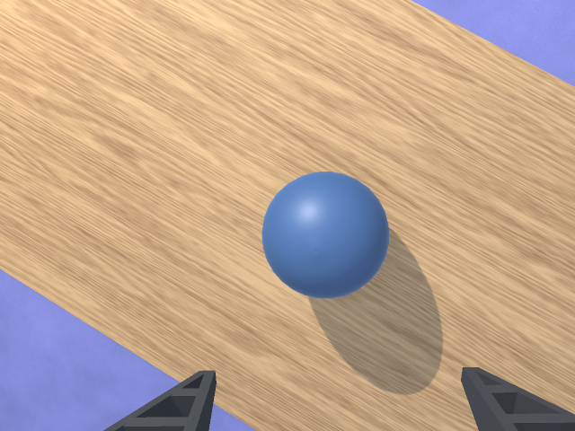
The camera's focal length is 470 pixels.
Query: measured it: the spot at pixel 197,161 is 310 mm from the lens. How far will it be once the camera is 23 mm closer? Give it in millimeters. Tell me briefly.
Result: That comes to 287 mm.
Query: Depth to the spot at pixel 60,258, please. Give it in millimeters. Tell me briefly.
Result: The depth is 345 mm.
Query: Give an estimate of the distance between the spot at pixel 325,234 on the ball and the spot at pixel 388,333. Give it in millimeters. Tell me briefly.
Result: 112 mm
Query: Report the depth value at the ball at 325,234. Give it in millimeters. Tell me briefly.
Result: 230 mm from the camera.
